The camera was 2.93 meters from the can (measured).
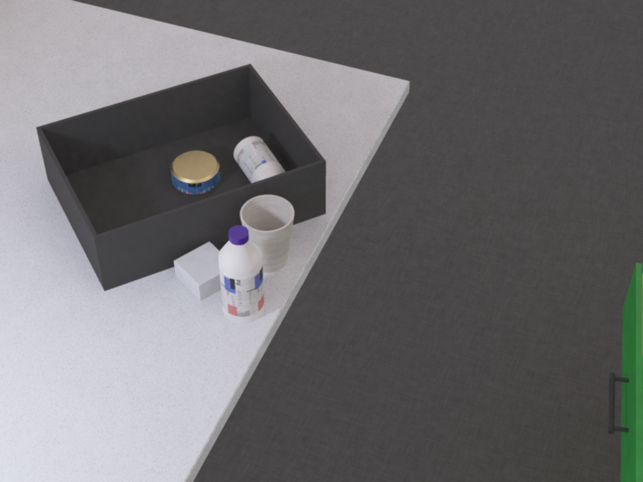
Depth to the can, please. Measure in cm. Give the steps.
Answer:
Distance ≈ 293.0 cm (your figure)
So the depth is 293.0 cm.
